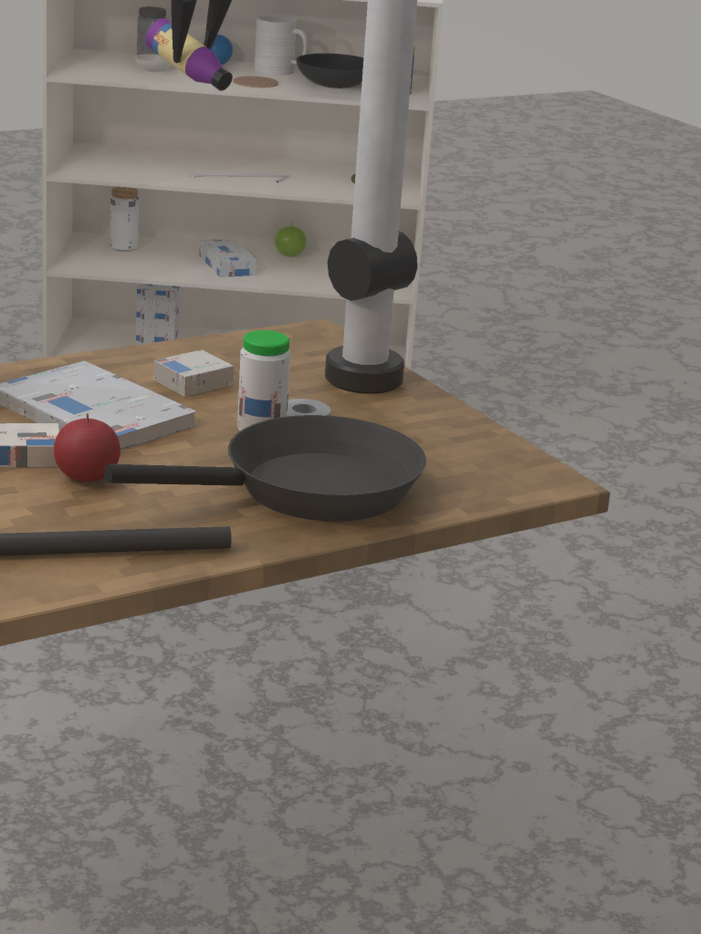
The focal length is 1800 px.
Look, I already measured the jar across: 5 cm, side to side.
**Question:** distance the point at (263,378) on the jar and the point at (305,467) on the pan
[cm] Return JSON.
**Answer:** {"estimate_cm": 11}

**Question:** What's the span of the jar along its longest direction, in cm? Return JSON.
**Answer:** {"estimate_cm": 9}

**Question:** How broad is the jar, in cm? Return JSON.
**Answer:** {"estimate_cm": 5}

